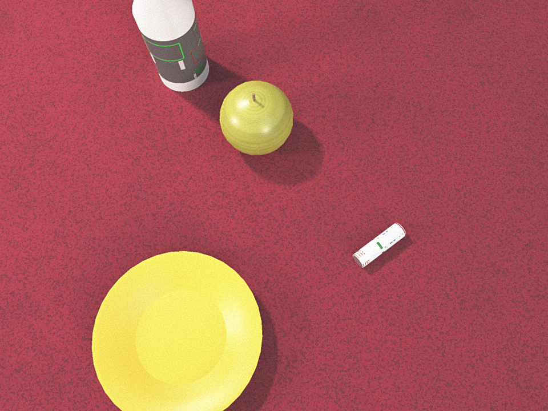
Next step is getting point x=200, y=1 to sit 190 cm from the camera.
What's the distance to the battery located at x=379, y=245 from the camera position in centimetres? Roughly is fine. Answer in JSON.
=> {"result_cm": 43}
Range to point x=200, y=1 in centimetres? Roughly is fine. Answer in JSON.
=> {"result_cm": 54}
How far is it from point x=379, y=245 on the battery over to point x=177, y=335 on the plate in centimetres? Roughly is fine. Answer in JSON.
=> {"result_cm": 19}
